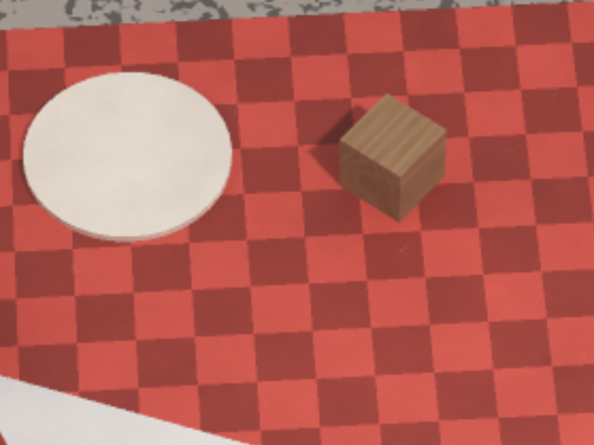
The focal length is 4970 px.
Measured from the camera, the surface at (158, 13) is 3.75 m away.
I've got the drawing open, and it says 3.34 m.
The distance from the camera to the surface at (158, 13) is 3.34 m.
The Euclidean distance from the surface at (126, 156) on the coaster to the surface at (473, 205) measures 0.16 m.
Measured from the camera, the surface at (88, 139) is 2.22 m away.
